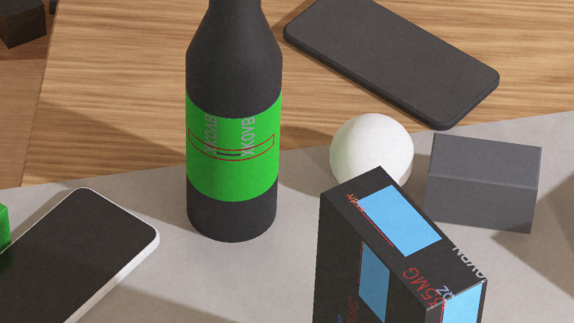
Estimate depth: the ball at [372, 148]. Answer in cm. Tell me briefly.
Looks like 127.8 cm.
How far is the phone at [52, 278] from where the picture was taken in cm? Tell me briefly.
Close to 125.1 cm.
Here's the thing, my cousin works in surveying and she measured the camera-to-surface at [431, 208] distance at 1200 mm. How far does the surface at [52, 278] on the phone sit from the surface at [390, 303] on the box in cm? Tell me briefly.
Straight line: 26.3 cm.
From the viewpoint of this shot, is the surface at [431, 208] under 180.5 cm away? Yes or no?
Yes.
